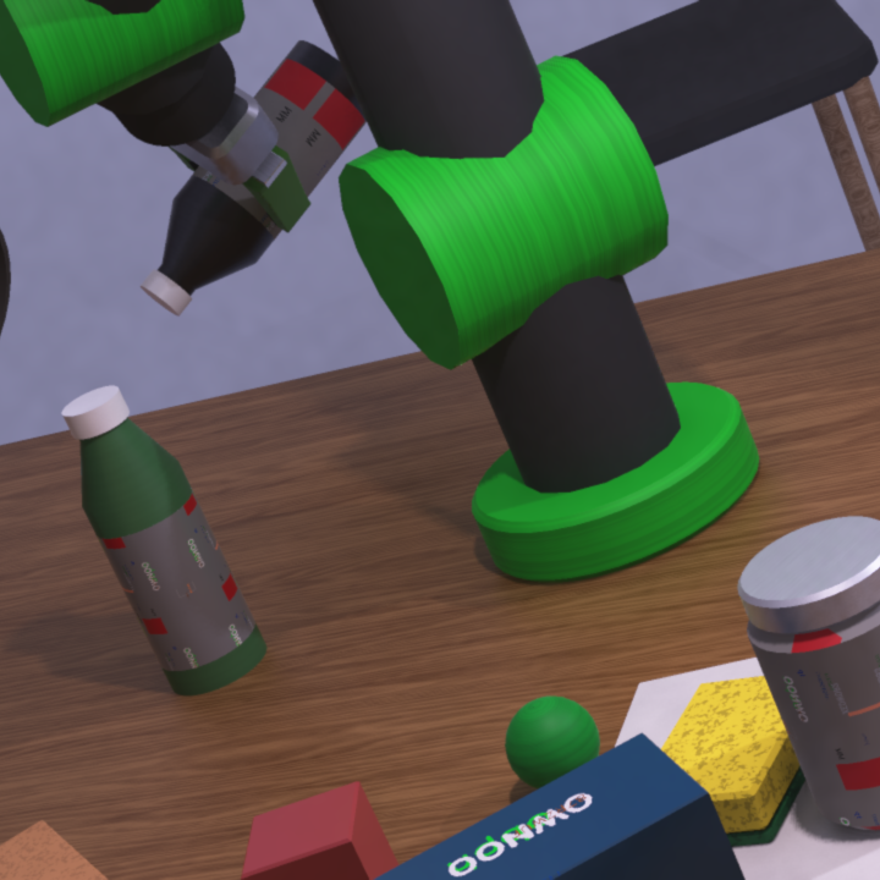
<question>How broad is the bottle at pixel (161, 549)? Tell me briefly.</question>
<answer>The bottle at pixel (161, 549) measures 51 millimetres across.</answer>
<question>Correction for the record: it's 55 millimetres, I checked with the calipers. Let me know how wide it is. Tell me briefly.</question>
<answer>The bottle at pixel (161, 549) has a width of 55 millimetres.</answer>
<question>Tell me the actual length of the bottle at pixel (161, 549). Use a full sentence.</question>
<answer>The span of the bottle at pixel (161, 549) along its longest direction is 174 millimetres.</answer>
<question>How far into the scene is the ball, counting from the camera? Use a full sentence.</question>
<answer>The range from the camera to the ball is 1296 millimetres.</answer>
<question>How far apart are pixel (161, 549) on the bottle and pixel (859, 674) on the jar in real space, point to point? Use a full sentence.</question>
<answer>The Euclidean distance from pixel (161, 549) on the bottle to pixel (859, 674) on the jar measures 509 millimetres.</answer>
